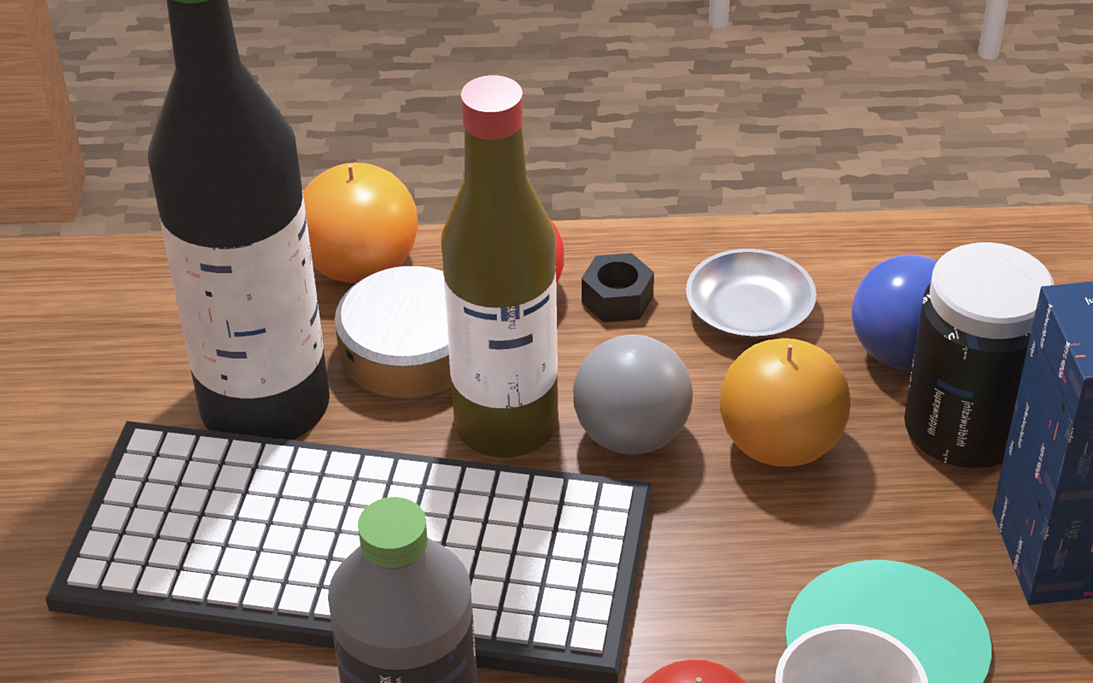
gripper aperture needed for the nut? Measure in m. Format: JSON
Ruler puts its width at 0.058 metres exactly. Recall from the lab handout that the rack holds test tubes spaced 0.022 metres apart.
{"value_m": 0.058}

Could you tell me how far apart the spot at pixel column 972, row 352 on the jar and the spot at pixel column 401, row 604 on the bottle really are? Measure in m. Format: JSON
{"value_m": 0.463}

